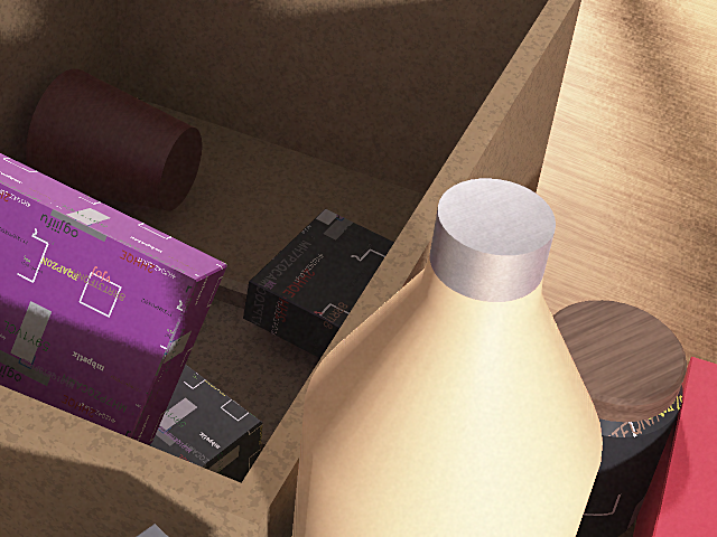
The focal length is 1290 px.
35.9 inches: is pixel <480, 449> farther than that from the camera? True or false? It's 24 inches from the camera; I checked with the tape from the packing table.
False.
